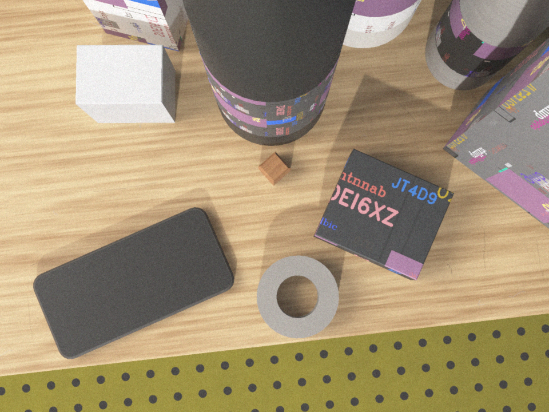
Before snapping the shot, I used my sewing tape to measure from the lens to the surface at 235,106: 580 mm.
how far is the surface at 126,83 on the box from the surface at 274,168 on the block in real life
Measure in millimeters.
~151 mm
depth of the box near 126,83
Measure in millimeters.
~636 mm
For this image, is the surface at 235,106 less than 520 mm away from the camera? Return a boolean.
false
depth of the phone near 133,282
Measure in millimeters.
~694 mm
